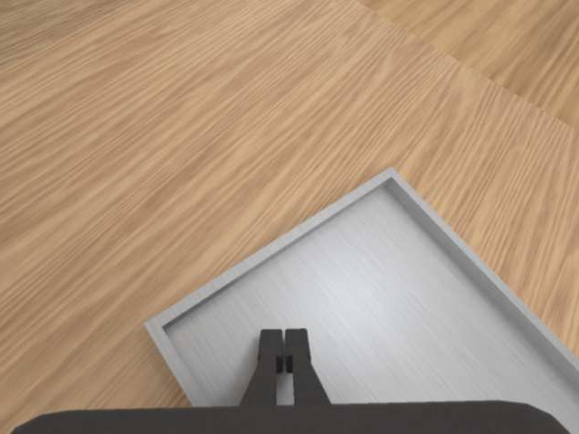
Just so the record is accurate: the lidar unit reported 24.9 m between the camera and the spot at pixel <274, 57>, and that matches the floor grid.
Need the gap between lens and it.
About 24.9 cm, going by the photo. Is 24.9 m a typo?
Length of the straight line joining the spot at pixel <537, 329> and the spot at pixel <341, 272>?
about 9.5 cm
